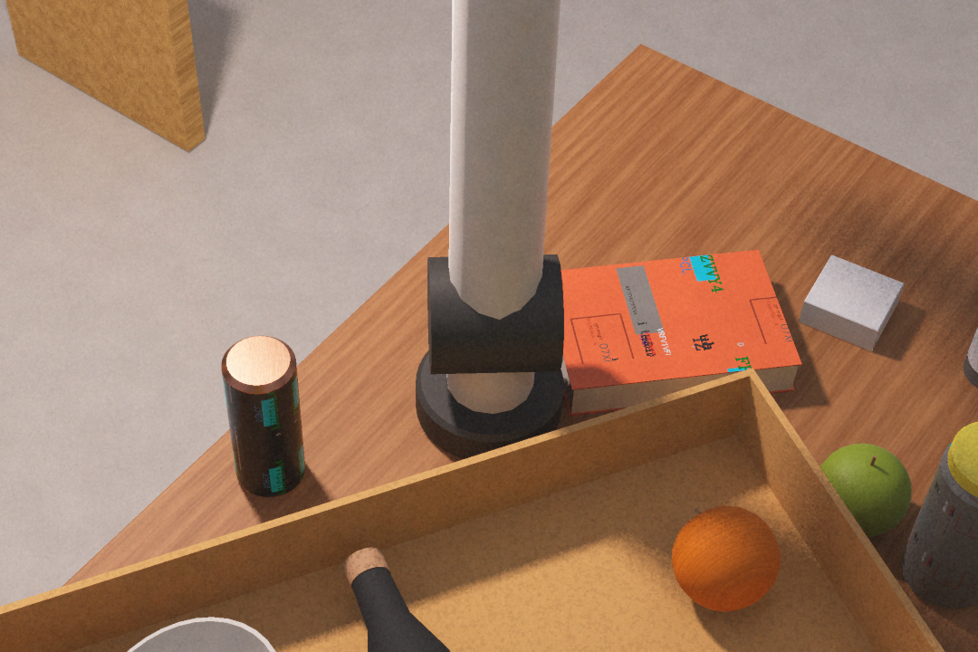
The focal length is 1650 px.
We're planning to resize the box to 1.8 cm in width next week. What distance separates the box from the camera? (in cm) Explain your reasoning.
Actual size ≈ 6.6 cm
Opposite edges: (812, 286), (889, 318)
Apparent size = √((889 − 812)² + (318 − 286)²) = 83 px
Depth = focal length × actual size ÷ apparent size = 1650 × 6.6 ÷ 83 = 131.2 cm
